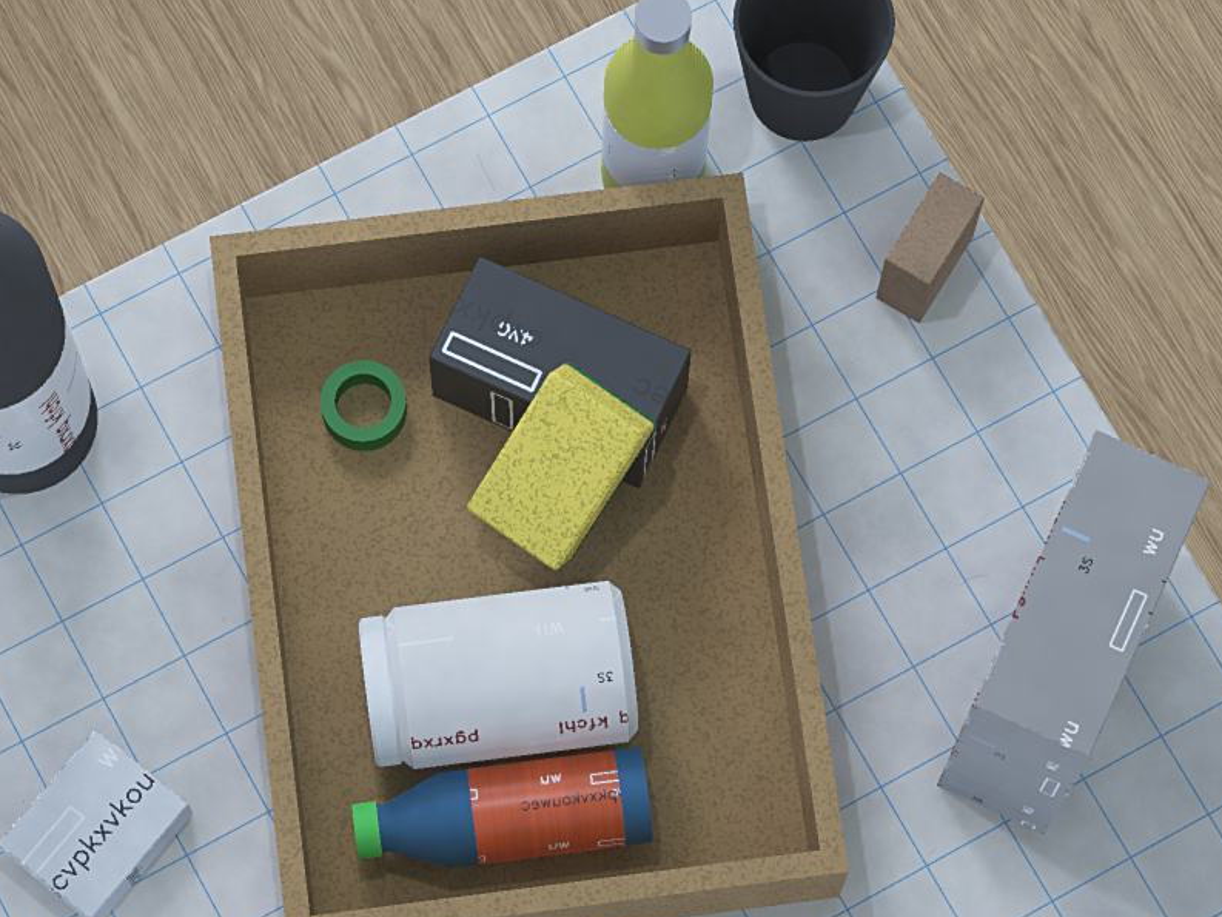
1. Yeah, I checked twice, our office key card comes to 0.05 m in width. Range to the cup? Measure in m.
2.33 m.
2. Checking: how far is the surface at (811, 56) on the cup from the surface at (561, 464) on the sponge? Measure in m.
The distance is about 0.32 m.
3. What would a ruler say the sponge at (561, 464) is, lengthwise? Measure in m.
Maybe 0.1 m.
